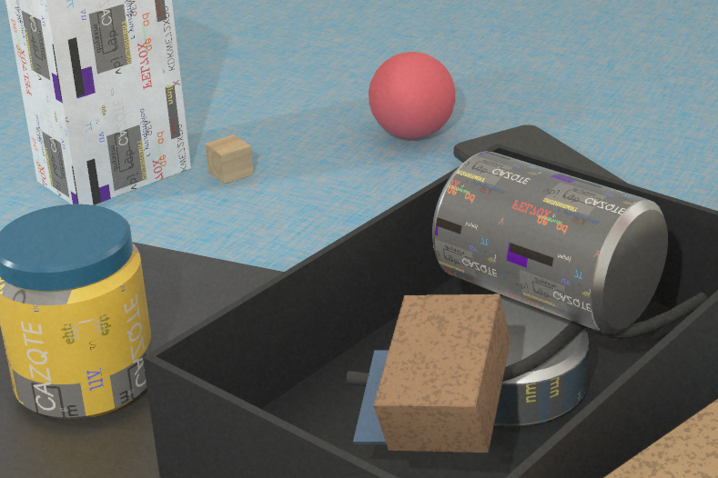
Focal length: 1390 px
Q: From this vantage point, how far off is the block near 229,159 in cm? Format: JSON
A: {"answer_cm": 100.7}
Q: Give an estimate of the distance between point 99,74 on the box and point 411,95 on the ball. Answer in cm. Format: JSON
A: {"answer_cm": 22.8}
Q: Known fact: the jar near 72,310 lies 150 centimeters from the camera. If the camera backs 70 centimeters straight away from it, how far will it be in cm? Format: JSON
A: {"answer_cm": 220}
